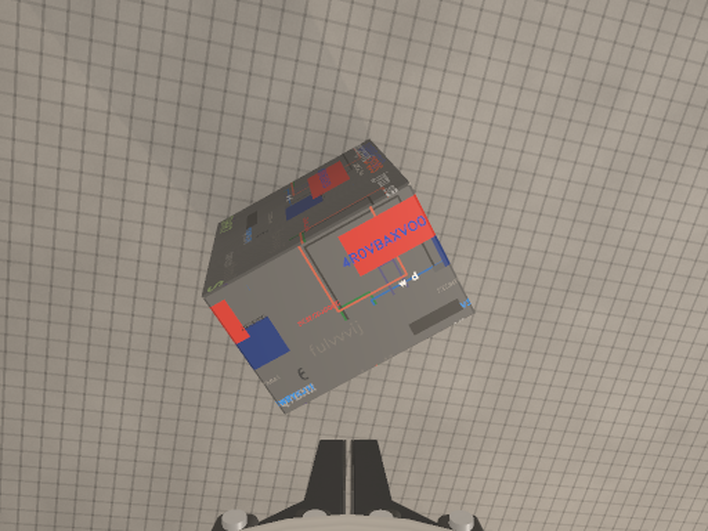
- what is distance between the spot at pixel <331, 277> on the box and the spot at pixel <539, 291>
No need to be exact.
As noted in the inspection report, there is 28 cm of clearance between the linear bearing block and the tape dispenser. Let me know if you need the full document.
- 15 cm.
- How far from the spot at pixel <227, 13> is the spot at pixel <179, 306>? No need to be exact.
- 13 cm.
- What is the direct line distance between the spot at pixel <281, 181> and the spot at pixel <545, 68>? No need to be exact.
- 13 cm.
